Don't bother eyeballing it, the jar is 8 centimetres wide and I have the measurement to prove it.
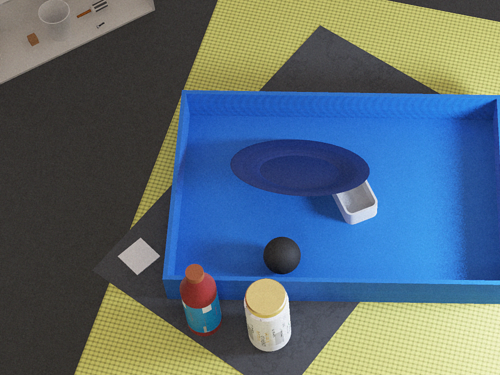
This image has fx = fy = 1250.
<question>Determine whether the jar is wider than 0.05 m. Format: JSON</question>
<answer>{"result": true}</answer>
